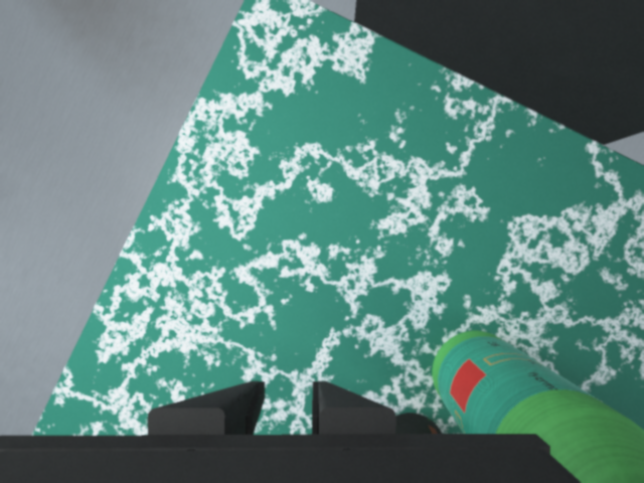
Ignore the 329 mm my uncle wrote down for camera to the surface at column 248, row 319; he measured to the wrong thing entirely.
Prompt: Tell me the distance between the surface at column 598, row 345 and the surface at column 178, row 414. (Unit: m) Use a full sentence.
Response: The surface at column 598, row 345 and the surface at column 178, row 414 are 0.306 meters apart.

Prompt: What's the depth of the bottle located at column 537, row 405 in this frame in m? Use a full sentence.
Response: The camera sees the bottle located at column 537, row 405 at a depth of 0.155 meters.

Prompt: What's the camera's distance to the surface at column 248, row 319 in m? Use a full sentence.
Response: The distance between the lens and the surface at column 248, row 319 is 0.268 meters.

